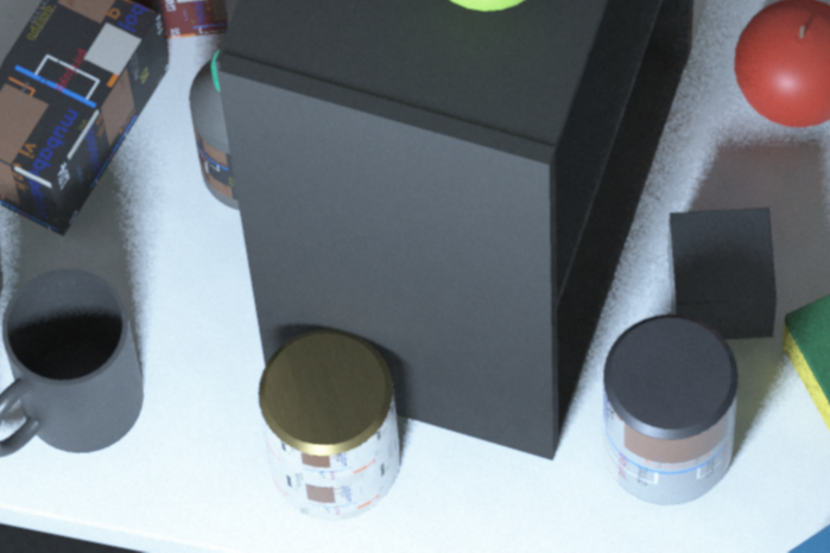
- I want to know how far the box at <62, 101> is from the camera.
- The range from the camera to the box at <62, 101> is 2.64 m.
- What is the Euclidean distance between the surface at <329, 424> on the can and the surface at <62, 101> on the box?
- The 3D distance between the surface at <329, 424> on the can and the surface at <62, 101> on the box comes to 0.27 m.
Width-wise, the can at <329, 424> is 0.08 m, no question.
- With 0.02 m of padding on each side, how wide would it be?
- That would be 0.12 m.
